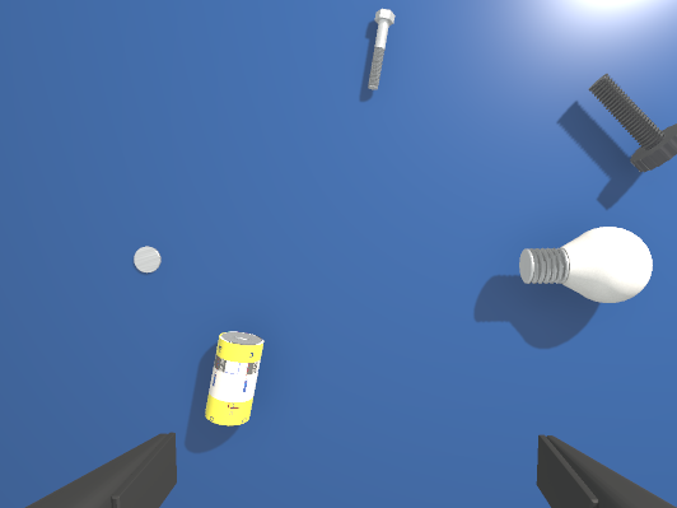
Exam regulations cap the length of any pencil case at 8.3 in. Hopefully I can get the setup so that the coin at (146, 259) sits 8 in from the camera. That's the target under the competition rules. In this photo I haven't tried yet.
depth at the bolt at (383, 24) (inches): 13
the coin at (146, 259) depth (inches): 14
